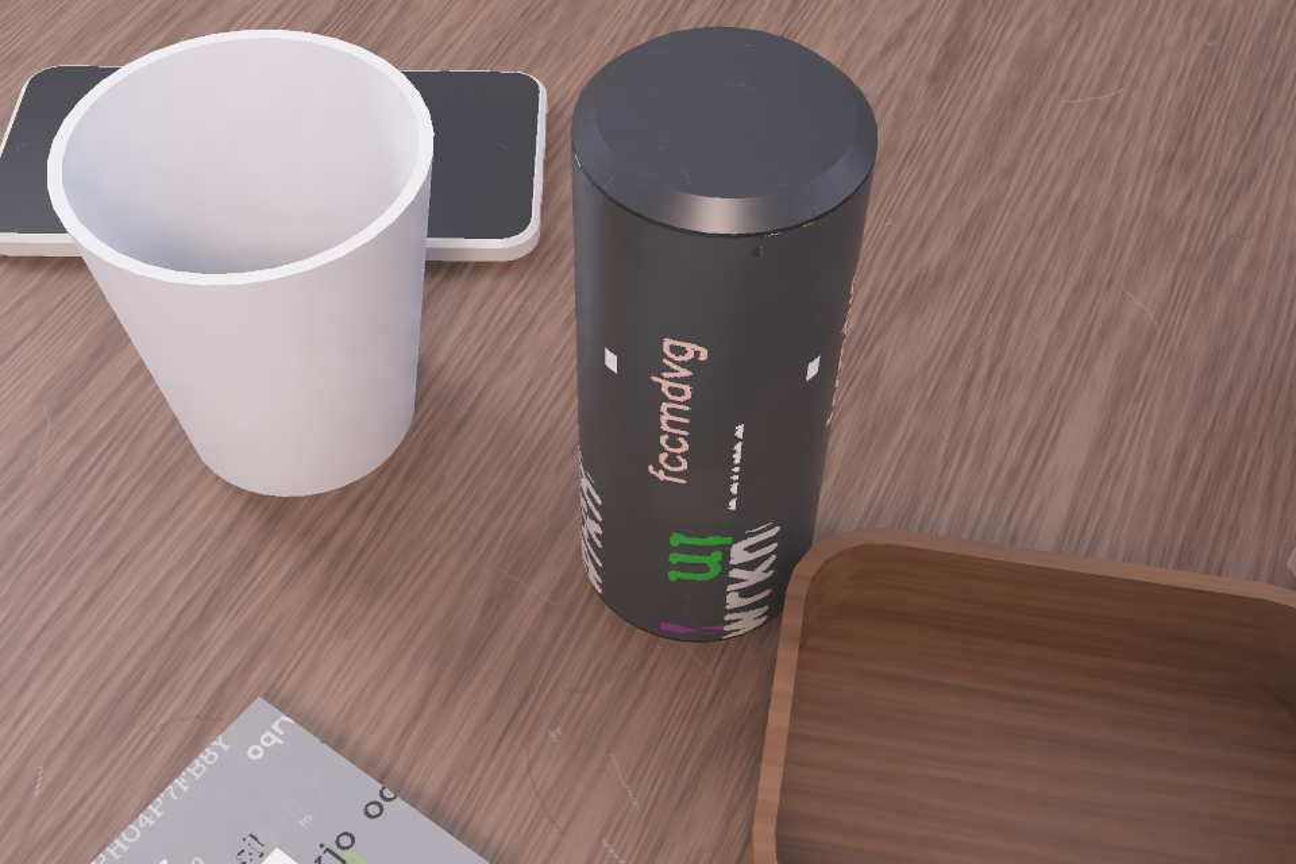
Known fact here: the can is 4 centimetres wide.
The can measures 4 centimetres across.
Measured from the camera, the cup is 31 centimetres away.
